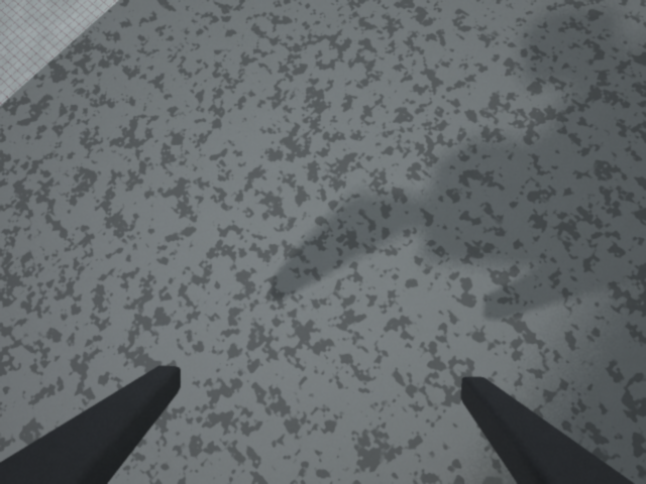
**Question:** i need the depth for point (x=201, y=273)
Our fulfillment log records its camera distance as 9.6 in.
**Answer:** 9.6 in.

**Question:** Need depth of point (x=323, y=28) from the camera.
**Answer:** 11.1 in.

